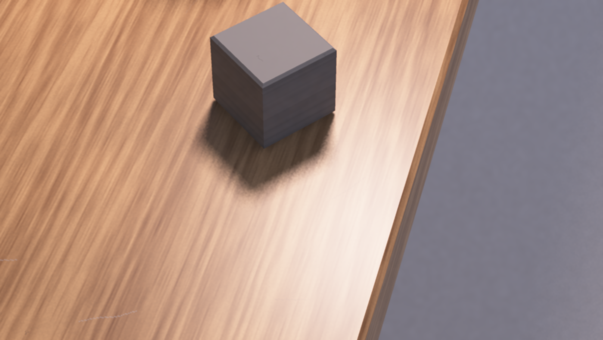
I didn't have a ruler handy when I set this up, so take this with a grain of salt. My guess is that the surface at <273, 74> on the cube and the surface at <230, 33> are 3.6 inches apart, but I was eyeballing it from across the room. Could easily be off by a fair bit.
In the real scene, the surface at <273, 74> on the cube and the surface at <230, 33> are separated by 0.9 inches, point to point.
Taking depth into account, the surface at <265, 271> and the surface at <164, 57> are 3.7 inches apart.
